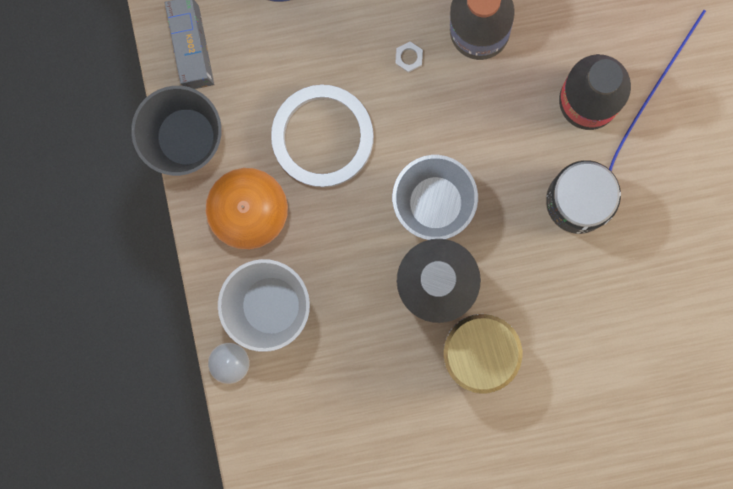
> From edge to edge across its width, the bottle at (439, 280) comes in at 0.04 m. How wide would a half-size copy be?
0.02 m
